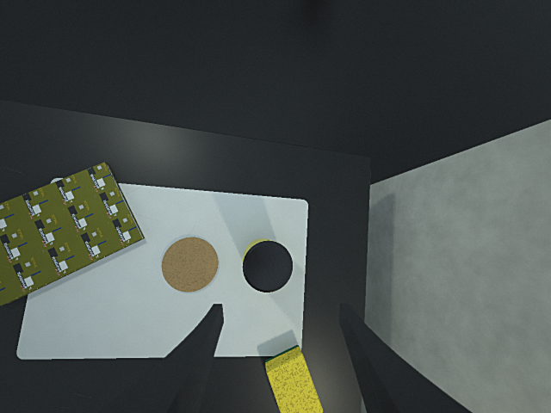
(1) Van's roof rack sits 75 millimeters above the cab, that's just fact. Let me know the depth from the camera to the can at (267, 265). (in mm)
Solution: 306 millimeters.
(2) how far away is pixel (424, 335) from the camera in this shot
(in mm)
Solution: 471 millimeters.
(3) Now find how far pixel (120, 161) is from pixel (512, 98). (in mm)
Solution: 2407 millimeters.
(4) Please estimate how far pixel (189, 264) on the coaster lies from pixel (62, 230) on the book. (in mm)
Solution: 217 millimeters.
